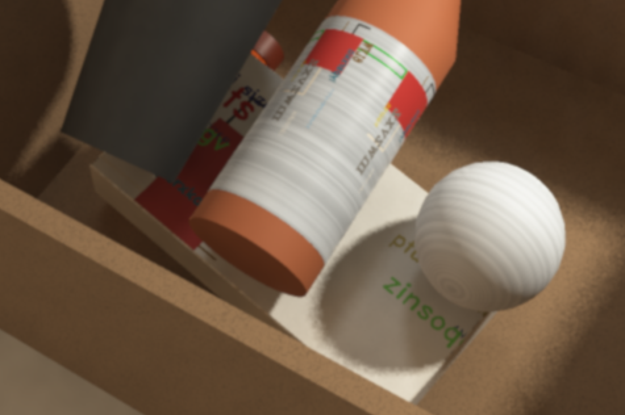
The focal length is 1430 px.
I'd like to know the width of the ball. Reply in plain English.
The physical width of the ball comes out to 6.4 cm.
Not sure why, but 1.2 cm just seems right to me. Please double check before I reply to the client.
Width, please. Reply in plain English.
The width of the ball is 6.4 cm.
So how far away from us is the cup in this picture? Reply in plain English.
Measured from the camera, the cup is 61.7 cm away.
